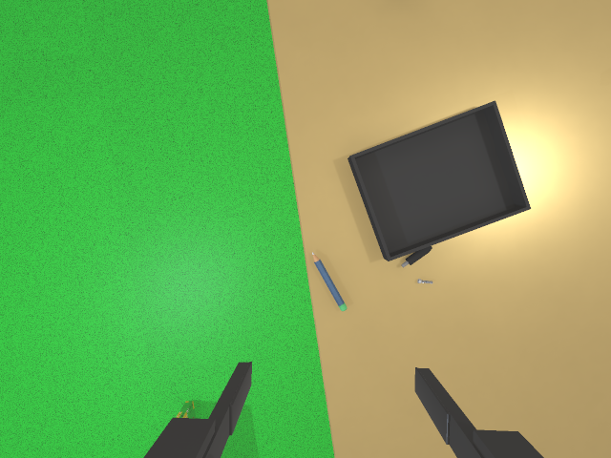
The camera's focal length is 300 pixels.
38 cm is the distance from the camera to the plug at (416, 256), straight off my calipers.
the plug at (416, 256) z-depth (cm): 38
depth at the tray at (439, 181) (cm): 38.2
